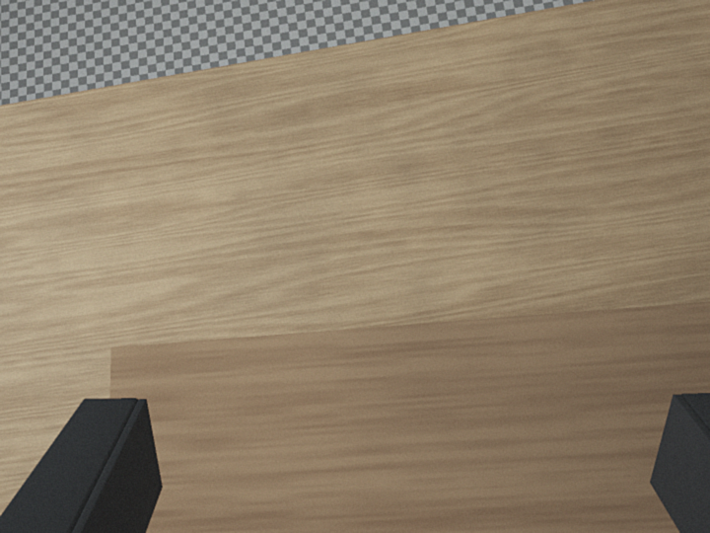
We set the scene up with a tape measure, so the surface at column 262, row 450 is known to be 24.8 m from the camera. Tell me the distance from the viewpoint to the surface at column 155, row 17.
It's 115.4 cm away.
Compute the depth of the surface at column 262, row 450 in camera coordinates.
That 24.8 m doesn't fit this picture. I'd estimate 24.8 cm.
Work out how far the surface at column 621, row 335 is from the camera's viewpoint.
That's 24.4 cm.
